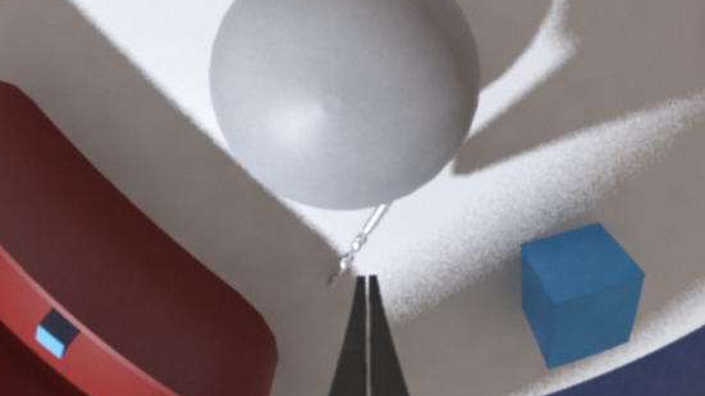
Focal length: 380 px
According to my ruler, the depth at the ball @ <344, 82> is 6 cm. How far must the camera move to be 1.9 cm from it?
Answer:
4.1 cm
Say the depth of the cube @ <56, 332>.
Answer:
approx. 16.7 cm
